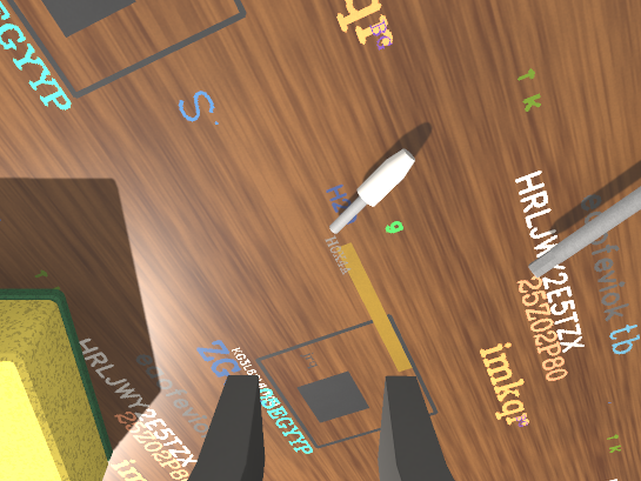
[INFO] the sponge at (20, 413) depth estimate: 20 cm
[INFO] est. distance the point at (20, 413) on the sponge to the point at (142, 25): 15 cm
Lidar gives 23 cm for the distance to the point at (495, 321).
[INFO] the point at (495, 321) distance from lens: 23 cm
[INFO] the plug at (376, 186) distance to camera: 19 cm
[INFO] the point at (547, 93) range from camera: 18 cm
